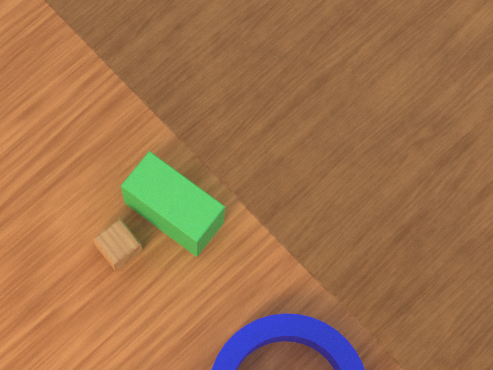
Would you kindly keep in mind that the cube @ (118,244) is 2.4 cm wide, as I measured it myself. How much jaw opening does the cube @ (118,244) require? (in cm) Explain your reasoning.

Real span: about 2.4 cm (your figure)
So the width is 2.4 cm.
